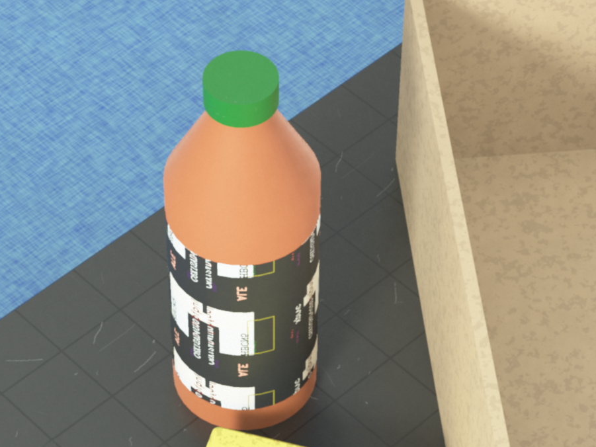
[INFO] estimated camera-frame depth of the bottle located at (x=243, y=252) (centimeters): 96
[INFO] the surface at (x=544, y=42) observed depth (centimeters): 111
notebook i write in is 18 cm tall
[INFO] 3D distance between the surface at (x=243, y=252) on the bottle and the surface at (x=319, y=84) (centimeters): 117
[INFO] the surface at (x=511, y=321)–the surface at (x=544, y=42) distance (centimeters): 13
